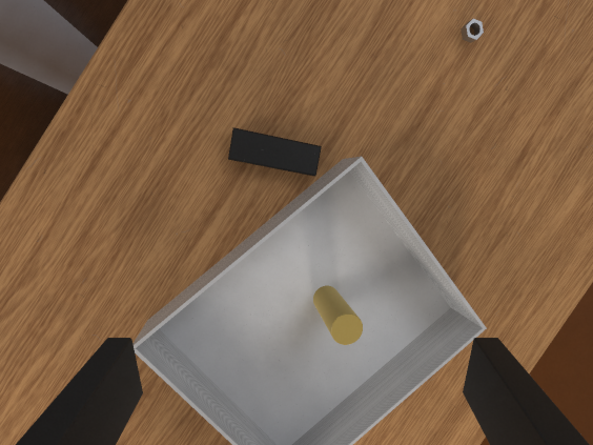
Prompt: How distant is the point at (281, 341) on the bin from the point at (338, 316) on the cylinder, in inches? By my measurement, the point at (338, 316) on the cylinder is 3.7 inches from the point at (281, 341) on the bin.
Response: 3.7 inches

